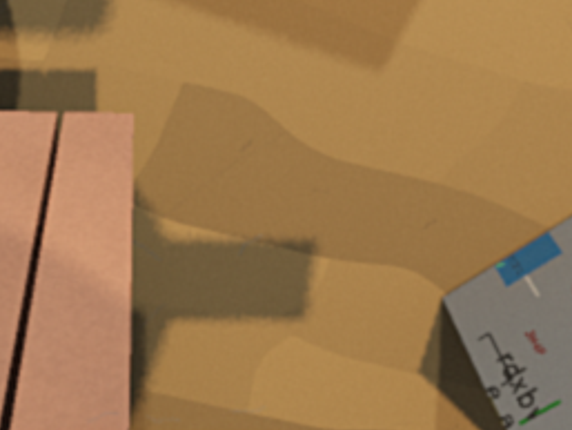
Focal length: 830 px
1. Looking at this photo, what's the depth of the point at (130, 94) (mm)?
167
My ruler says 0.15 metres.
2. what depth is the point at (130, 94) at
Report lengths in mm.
150
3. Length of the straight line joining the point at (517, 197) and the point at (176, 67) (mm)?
74
